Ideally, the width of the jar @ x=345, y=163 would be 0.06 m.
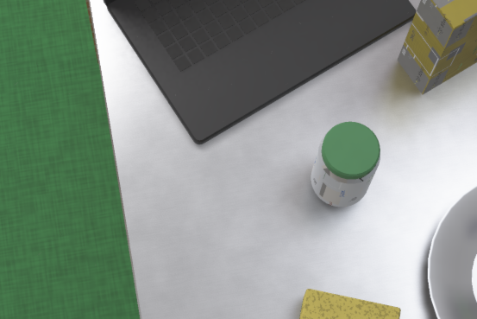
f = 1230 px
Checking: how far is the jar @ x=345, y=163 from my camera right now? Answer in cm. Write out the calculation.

Physical size ≈ 6.8 cm
Edges: (317, 151), (373, 176)
Size in the image = sqrt((373 - 317)^2 + (176 - 151)^2) = 61 px
Depth = focal length * physical size / size in the image = 1230 * 6.8 / 61 = 137.1 cm
